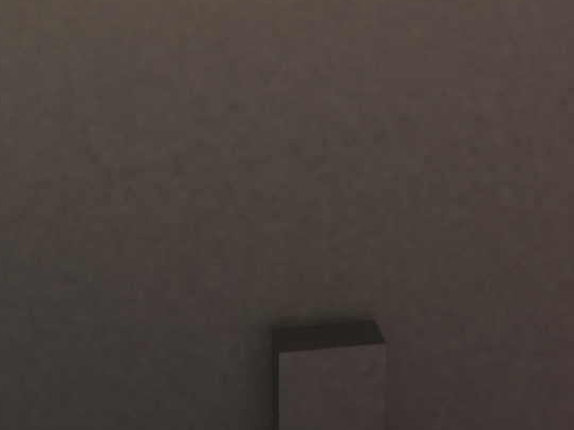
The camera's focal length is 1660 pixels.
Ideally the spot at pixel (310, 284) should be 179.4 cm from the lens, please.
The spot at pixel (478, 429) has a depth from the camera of 90.6 cm.
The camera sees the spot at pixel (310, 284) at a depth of 85 cm.
